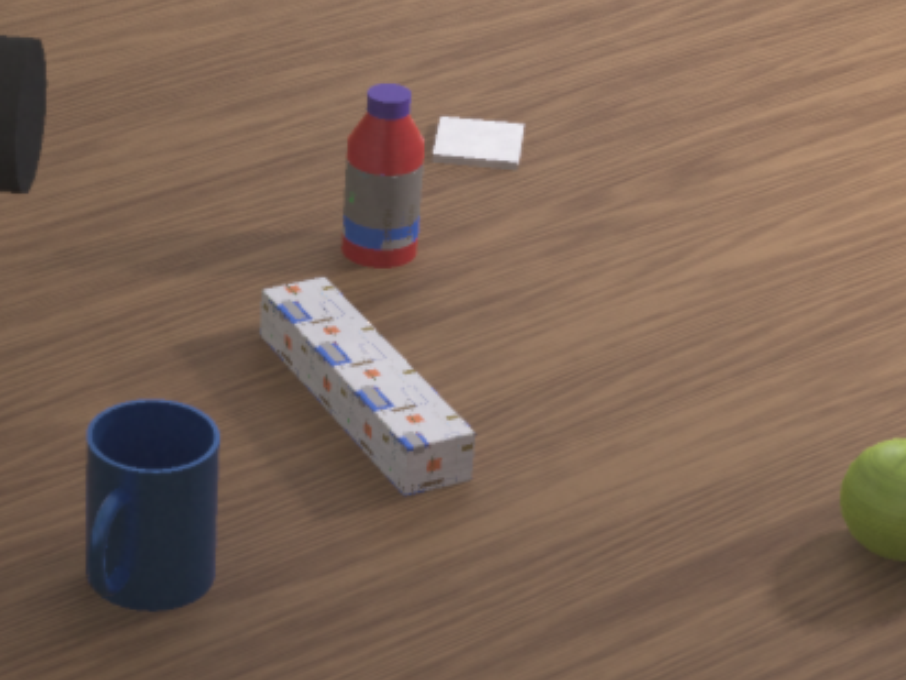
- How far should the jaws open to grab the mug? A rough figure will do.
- 7cm
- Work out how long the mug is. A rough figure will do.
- 12cm
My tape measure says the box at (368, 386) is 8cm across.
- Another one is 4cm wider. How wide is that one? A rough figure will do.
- 12cm
